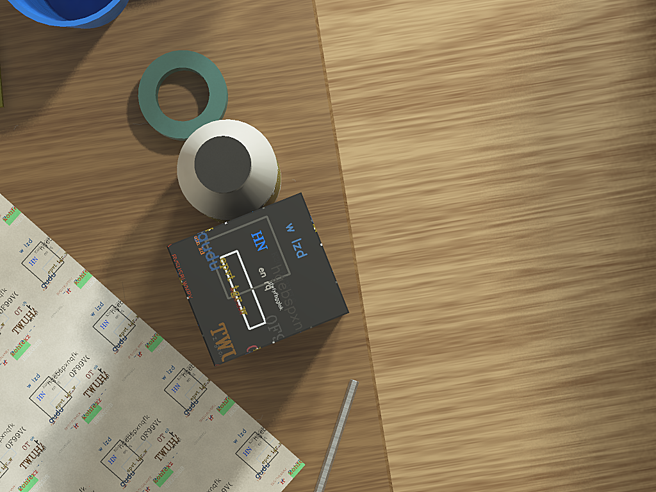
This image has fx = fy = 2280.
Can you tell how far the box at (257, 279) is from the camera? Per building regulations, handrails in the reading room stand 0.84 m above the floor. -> 1.17 m
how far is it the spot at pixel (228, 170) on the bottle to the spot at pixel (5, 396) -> 0.25 m
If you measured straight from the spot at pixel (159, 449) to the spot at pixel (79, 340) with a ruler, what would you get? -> 0.08 m
